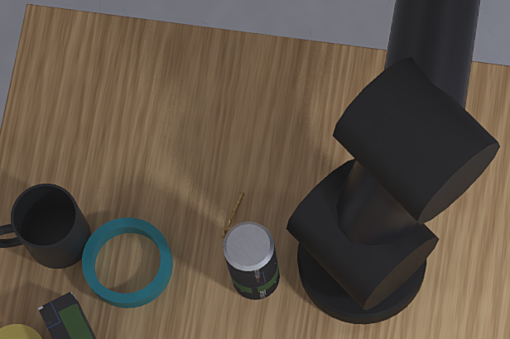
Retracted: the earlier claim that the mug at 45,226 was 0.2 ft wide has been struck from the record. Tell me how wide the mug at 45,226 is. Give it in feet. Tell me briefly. About 0.3 ft.
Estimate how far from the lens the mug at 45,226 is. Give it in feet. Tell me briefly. That's 5.8 ft.
